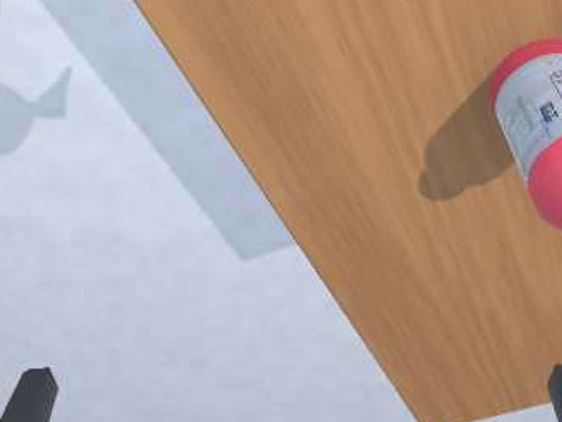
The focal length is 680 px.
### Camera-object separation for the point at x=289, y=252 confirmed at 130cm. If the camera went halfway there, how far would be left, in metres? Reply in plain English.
Going by the figure you gave, it's 0.65 m.

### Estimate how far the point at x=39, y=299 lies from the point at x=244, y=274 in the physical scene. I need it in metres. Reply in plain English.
It comes to 0.42 m.

